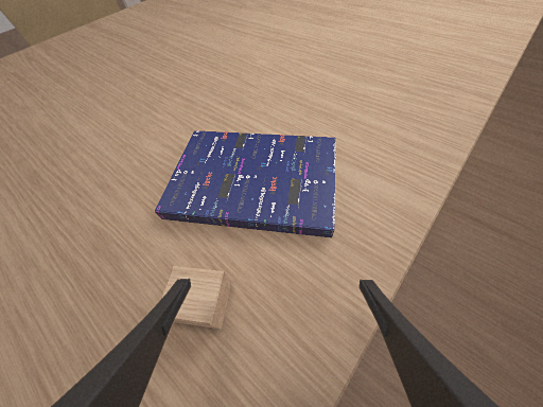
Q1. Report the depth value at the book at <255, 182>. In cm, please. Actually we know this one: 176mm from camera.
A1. 17.6

